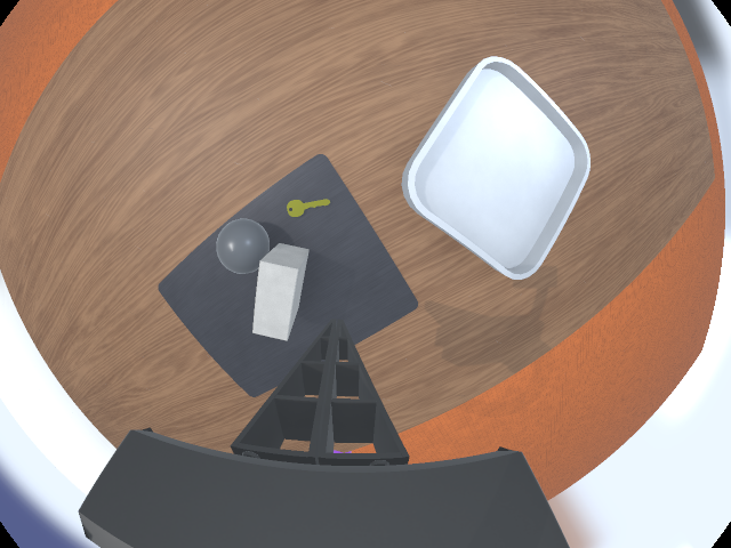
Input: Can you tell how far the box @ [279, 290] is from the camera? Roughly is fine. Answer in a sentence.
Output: The camera depth at the box @ [279, 290] is 23 cm.
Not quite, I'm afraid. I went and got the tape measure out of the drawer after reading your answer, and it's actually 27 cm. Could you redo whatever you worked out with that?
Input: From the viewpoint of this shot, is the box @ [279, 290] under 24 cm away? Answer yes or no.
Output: No.
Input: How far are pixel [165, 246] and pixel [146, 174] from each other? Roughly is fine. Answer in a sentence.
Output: The straight-line distance between pixel [165, 246] and pixel [146, 174] is 11 cm.
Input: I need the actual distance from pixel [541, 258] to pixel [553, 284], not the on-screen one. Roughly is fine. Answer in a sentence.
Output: Taking depth into account, pixel [541, 258] and pixel [553, 284] are 10 cm apart.
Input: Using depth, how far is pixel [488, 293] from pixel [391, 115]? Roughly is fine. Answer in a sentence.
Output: Measured in 3D, the distance from pixel [488, 293] to pixel [391, 115] is 29 cm.
